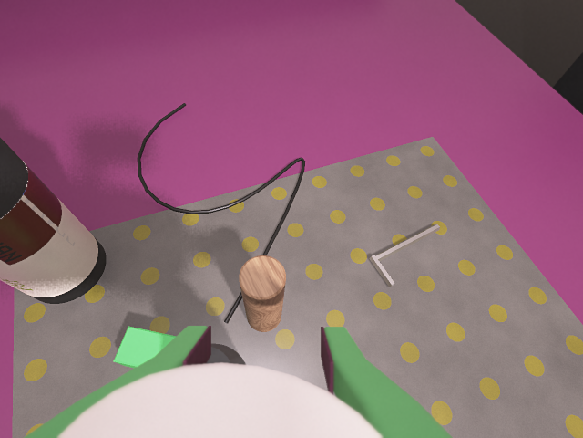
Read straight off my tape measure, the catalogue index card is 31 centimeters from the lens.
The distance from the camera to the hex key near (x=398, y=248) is 28.5 centimeters.
